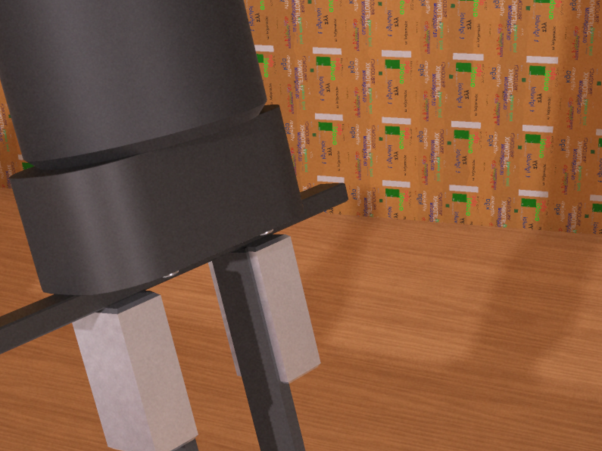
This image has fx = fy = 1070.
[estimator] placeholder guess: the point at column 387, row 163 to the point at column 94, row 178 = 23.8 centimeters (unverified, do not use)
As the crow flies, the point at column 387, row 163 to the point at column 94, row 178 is 238.5 centimeters.
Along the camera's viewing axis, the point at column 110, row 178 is 25.1 centimeters out.
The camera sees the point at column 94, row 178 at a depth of 25.1 centimeters.
